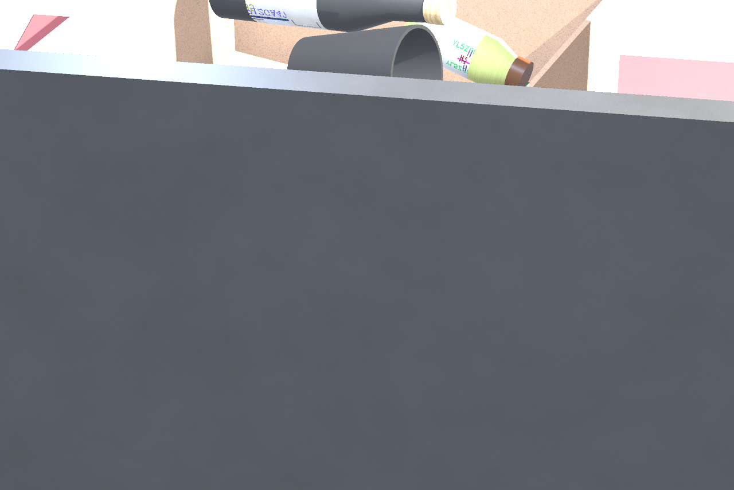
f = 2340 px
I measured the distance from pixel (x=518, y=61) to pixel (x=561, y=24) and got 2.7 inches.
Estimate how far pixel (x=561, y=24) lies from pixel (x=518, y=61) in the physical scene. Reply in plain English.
2.7 inches

